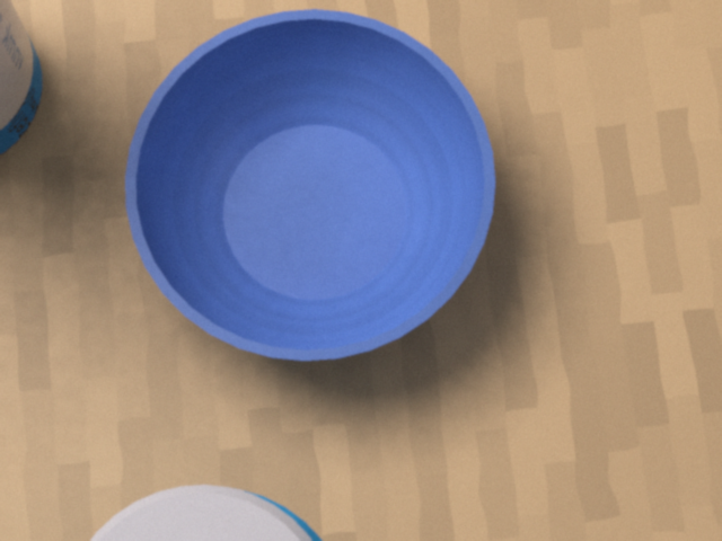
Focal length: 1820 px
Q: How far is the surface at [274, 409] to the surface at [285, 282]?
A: 0.037 meters
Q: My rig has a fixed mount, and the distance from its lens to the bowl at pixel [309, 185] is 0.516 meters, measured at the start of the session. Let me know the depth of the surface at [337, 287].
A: 0.508 meters
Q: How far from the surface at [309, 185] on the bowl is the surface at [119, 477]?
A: 0.098 meters
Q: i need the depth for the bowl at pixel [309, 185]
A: 0.516 meters
